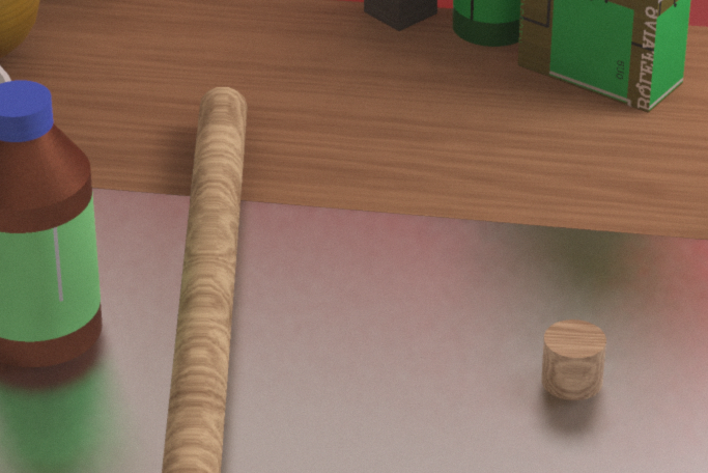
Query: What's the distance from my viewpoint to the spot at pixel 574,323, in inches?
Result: 41.9 in
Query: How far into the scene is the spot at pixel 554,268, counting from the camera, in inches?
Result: 44.8 in
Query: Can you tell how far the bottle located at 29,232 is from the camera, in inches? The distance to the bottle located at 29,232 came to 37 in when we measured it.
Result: 37 in
